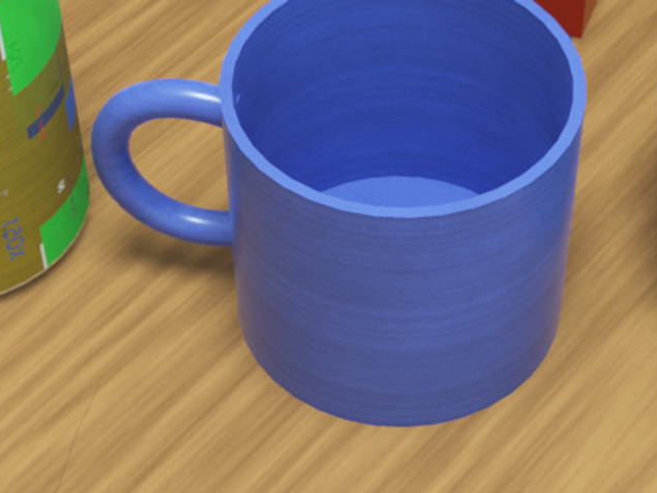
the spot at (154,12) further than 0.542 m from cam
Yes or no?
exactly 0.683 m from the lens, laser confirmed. yes
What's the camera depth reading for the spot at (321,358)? about 0.543 m
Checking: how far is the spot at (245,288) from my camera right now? about 0.555 m
